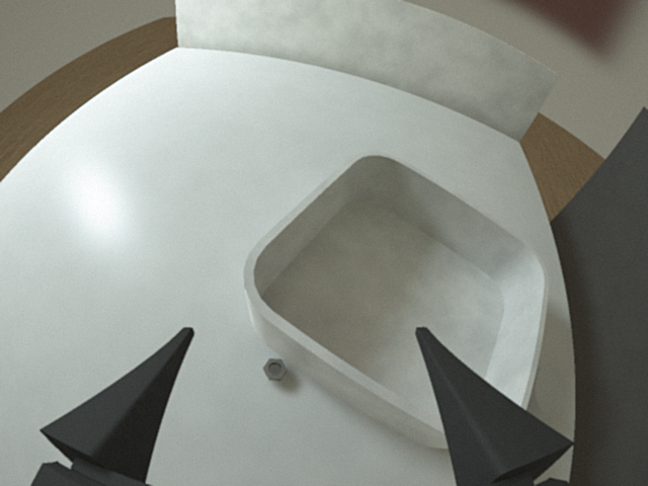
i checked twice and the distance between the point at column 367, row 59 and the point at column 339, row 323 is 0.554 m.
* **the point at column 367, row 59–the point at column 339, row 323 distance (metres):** 0.554
